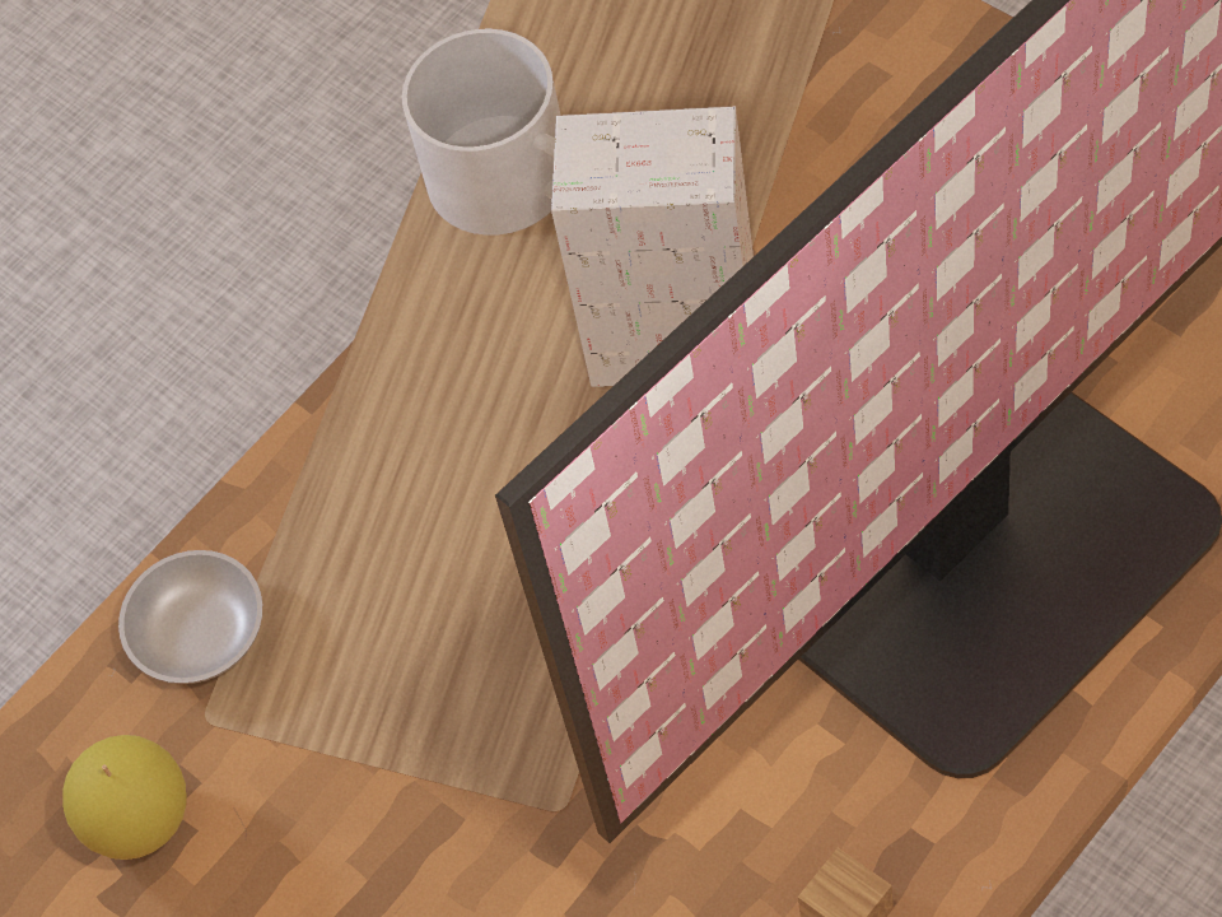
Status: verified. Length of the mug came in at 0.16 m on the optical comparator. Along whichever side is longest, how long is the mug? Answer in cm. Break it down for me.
Actual size = 16.0 cm (from the question)
No estimate is needed, so the answer is 16.0 cm.
